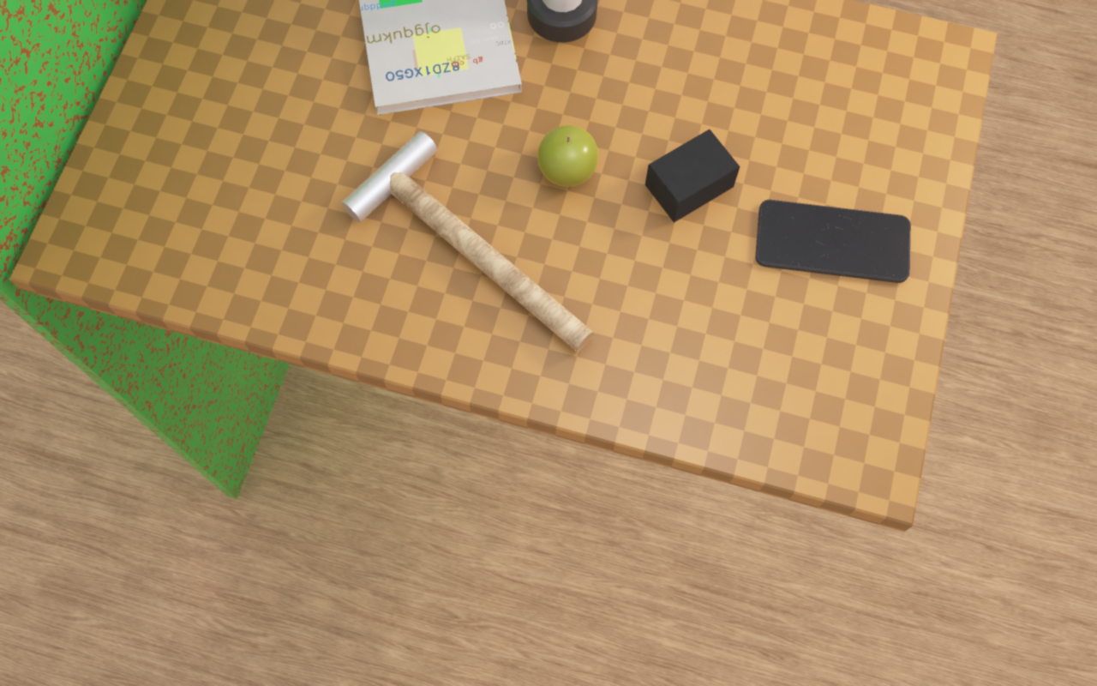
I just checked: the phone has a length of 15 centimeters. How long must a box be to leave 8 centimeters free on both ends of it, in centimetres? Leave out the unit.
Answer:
31
